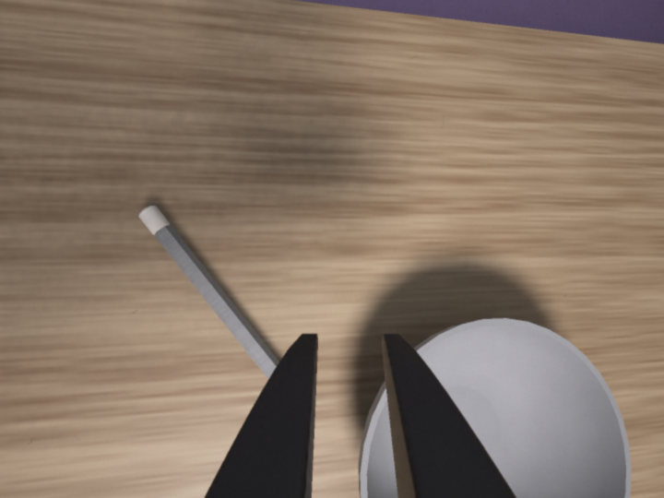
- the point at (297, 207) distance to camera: 21.8cm.
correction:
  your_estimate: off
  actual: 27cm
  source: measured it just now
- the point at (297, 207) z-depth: 27cm.
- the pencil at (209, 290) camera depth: 24.1cm.
